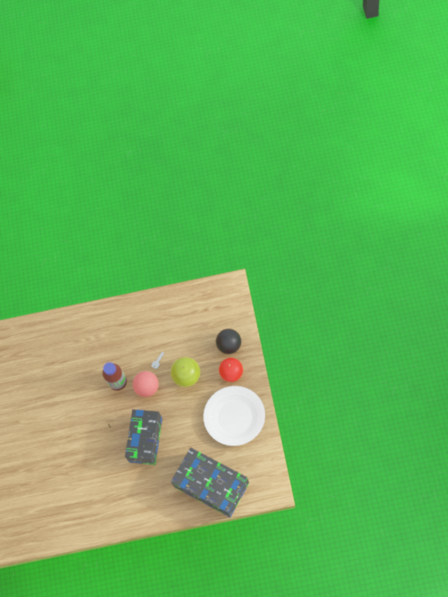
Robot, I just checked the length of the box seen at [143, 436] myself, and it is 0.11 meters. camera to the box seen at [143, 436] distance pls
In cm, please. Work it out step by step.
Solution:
Actual span ≈ 11.0 cm, as given
Opposite edges: (139, 463), (147, 410)
Span in pixels = √((147 − 139)² + (463 − 410)²) = 54 px
Focal length ≈ 1080 px
Depth = focal length × actual span ÷ span in pixels = 1080 × 11.0 ÷ 54 = 220.0 cm
